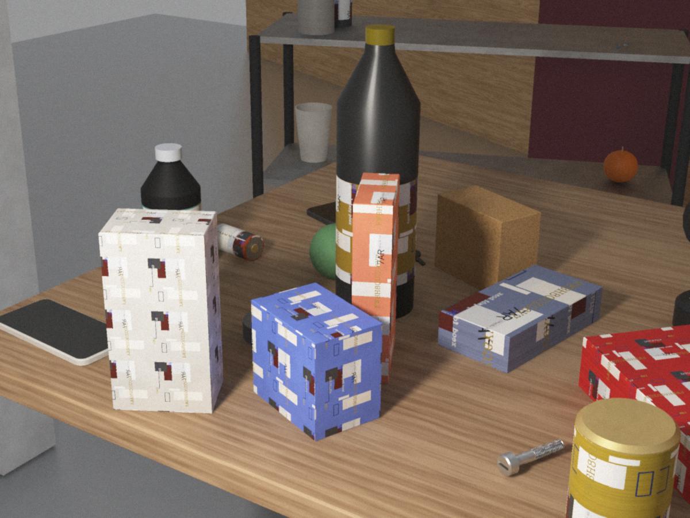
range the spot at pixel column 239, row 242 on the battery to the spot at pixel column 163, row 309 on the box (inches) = 14.5
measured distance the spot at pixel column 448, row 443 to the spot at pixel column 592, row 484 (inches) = 7.9
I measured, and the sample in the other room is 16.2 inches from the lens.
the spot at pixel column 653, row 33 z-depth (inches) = 82.2
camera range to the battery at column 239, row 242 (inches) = 51.7
